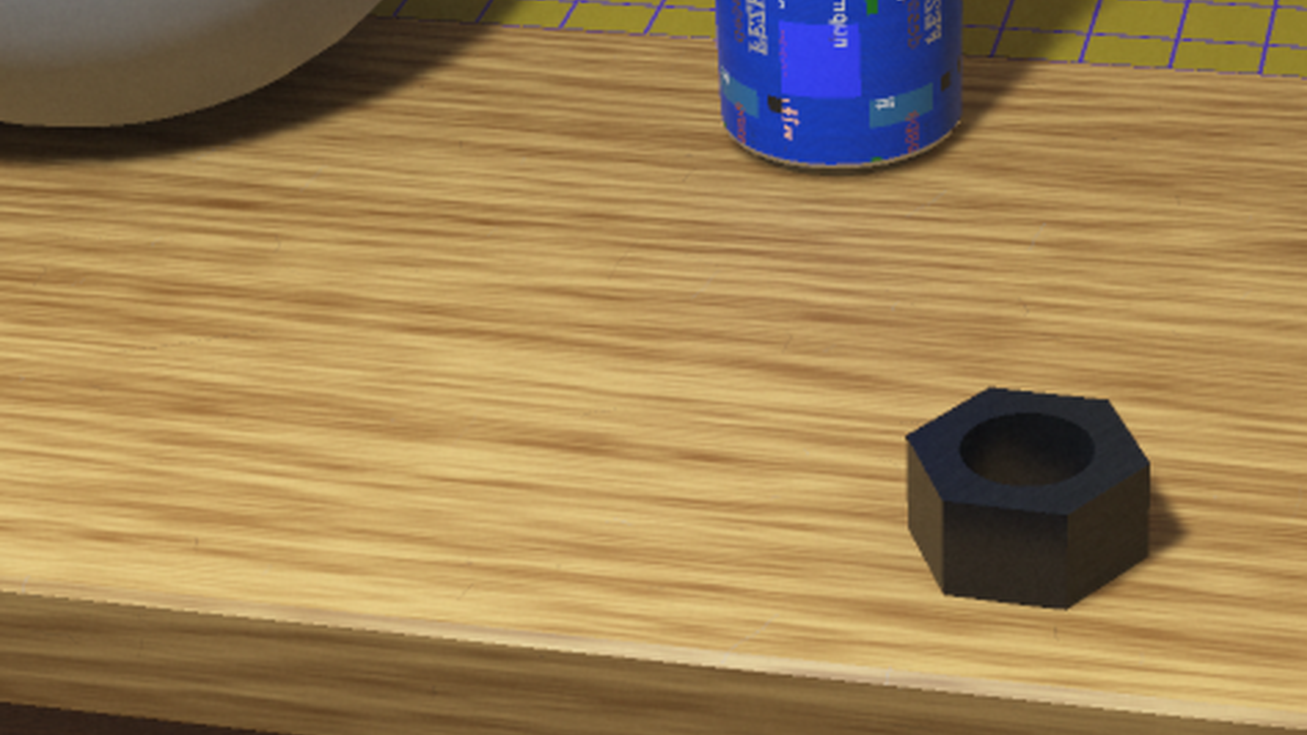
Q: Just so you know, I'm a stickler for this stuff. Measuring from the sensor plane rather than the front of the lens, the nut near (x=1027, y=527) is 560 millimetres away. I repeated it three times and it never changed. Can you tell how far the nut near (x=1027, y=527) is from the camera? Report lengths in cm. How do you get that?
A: Depth: about 56.0 cm (from the question)
So the depth is 56.0 cm.
